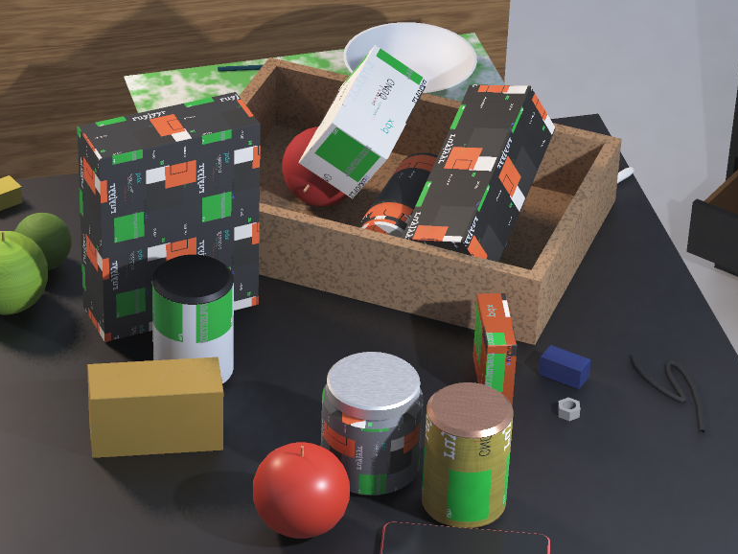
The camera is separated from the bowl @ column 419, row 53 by 305cm.
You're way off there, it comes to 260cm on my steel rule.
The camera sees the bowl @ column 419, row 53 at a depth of 260cm.
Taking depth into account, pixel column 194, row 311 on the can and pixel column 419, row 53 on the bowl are 54cm apart.
